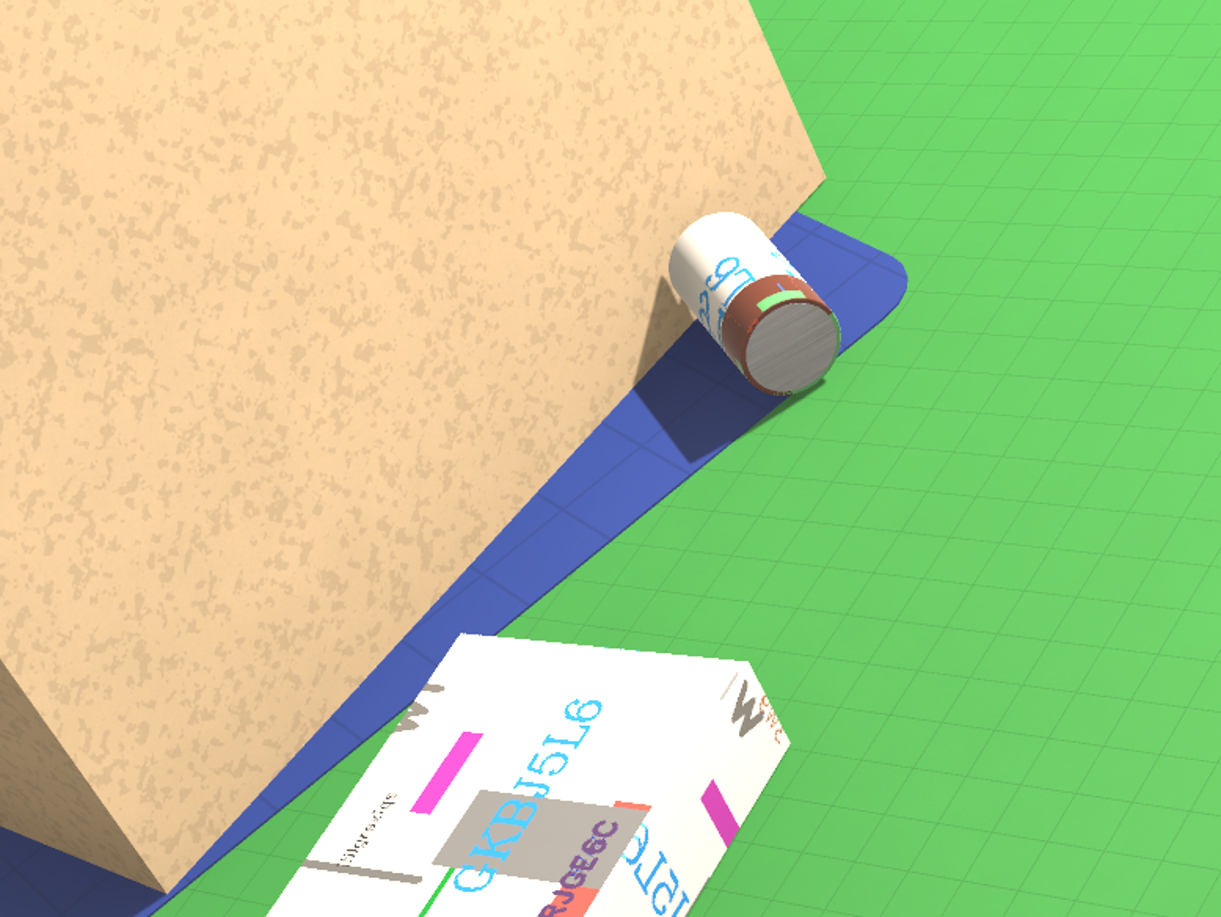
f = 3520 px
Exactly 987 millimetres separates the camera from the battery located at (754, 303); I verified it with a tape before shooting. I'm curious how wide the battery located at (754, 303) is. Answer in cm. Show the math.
Distance from the camera = 98.7 cm (given)
Opposite edges: (714, 338), (793, 269)
Span in pixels = sqrt((793 - 714)**2 + (338 - 269)**2) = 105 px
Real span = distance from the camera * span in pixels / focal length = 98.7 * 105 / 3520 = 2.9 cm
